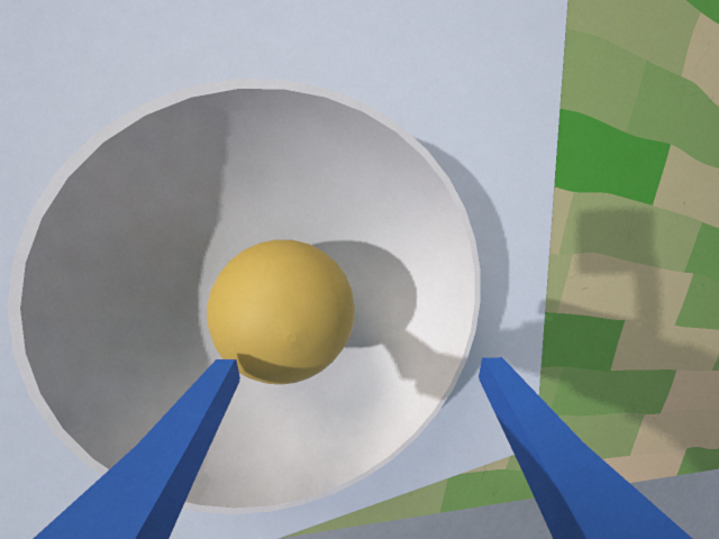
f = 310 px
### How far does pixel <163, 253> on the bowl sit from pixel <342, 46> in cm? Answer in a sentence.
Taking depth into account, pixel <163, 253> on the bowl and pixel <342, 46> are 12.2 centimetres apart.

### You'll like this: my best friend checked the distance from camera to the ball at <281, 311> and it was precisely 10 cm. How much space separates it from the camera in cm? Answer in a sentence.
The ball at <281, 311> is at a depth of 10 centimetres.

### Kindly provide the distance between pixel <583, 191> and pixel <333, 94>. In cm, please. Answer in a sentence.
Taking depth into account, pixel <583, 191> and pixel <333, 94> are 18.5 centimetres apart.

